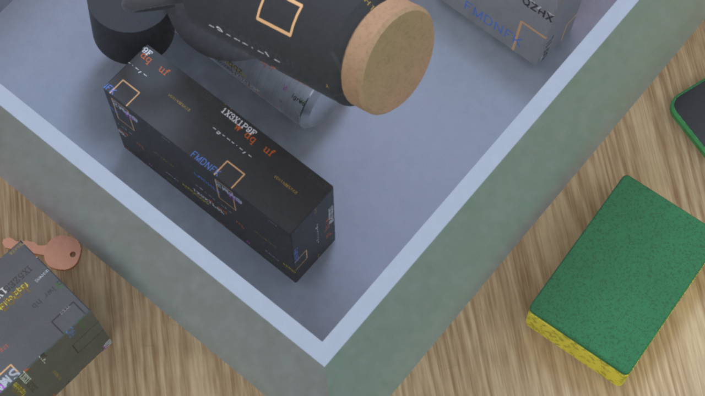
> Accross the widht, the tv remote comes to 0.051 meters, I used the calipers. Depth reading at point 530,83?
0.974 meters
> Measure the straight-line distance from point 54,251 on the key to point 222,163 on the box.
0.152 meters
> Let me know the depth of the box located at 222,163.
0.862 meters
